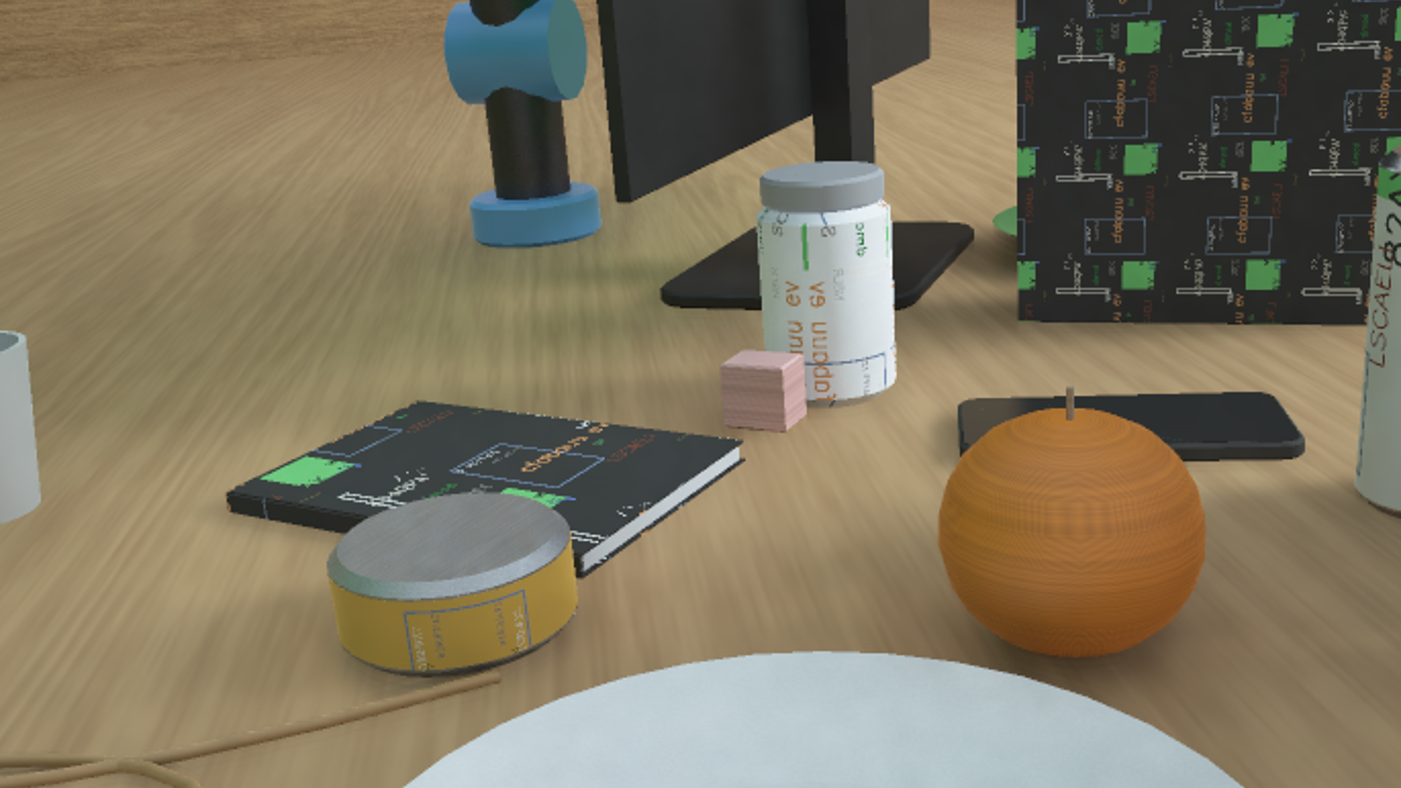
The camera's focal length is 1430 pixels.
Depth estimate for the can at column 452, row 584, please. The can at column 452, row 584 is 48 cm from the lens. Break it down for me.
Distance from the camera = 48.0 cm (from the question)
There's nothing to calculate: the depth is 48.0 cm.
